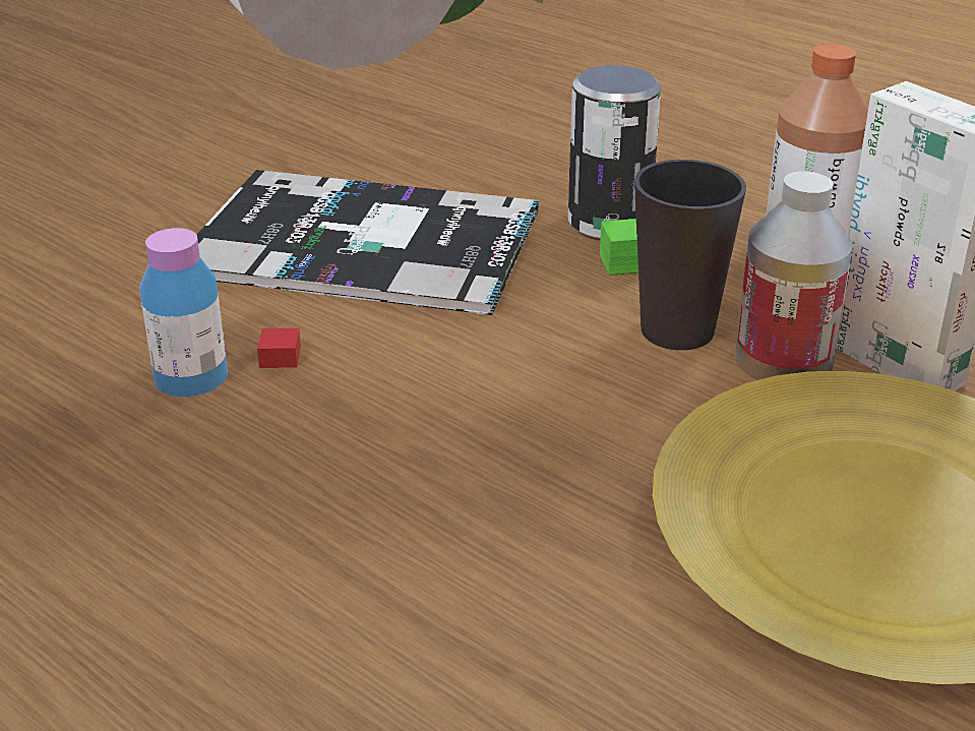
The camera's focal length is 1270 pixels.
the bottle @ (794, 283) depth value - 78 cm
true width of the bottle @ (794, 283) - 6.3 cm
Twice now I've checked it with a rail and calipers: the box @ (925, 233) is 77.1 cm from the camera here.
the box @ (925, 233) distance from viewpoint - 77.1 cm
